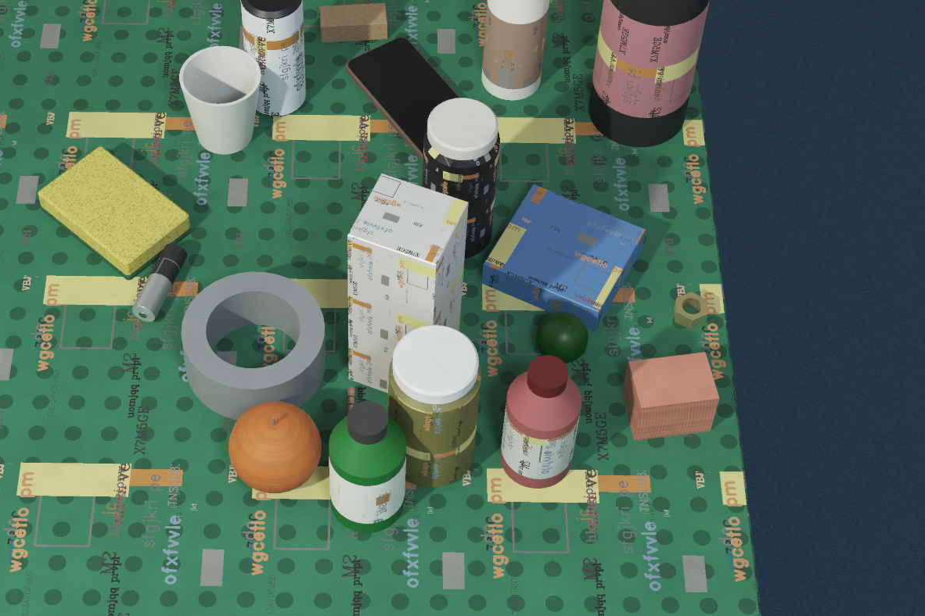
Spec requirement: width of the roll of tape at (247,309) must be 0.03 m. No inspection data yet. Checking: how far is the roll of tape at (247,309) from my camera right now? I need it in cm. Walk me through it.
Physical size ≈ 11.3 cm
Edges: (184, 353), (324, 334)
Size in pixels = √((324 - 184)² + (353 - 334)²) = 141 px
Focal length ≈ 1920 px
Depth = focal length × physical size / size in pixels = 1920 × 11.3 / 141 = 153.9 cm
